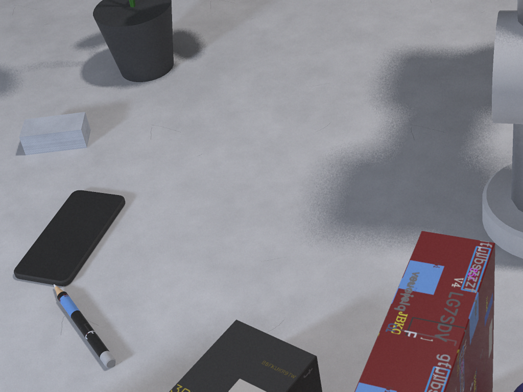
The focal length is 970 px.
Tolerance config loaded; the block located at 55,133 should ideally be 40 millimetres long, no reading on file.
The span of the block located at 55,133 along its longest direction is 89 millimetres.
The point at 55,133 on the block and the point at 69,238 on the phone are 189 millimetres apart.
